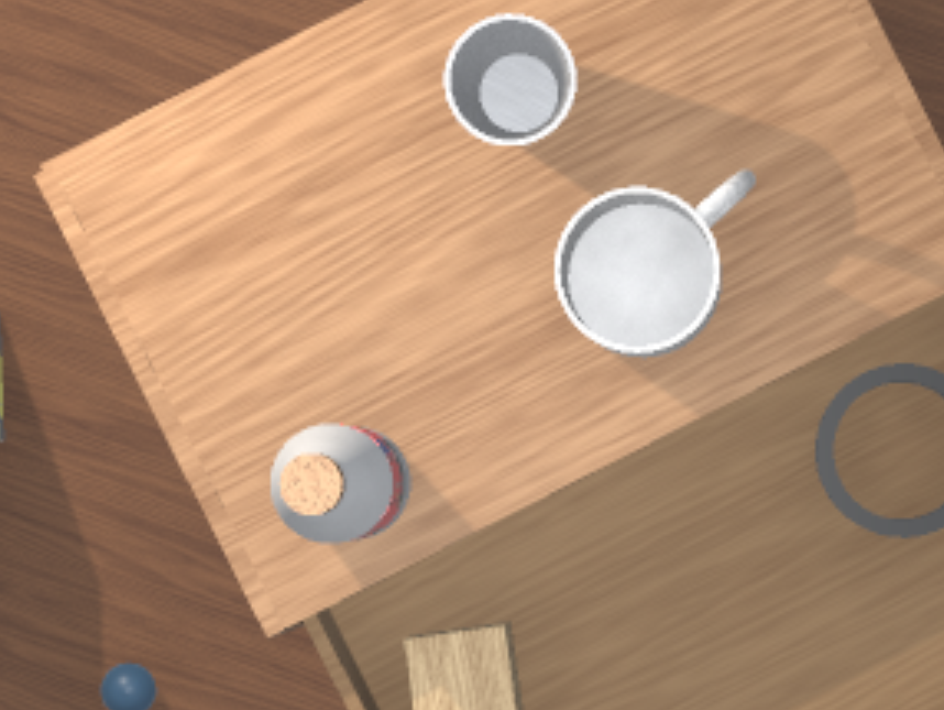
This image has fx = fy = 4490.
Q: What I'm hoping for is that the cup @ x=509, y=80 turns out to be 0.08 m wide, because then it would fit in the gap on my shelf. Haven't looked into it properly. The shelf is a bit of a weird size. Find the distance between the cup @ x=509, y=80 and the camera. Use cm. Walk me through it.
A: Real size ~ 6.9 cm
Edges: (447, 79), (575, 79)
Size in the image = 575 - 447 = 128 px
Distance from the camera = focal length * real size / size in the image = 4490 * 6.9 / 128 = 242.0 cm
